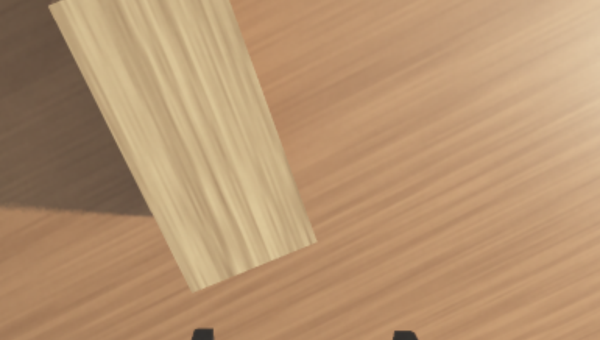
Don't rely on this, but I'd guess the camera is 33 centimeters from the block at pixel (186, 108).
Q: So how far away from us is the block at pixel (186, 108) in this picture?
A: roughly 18.8 centimeters
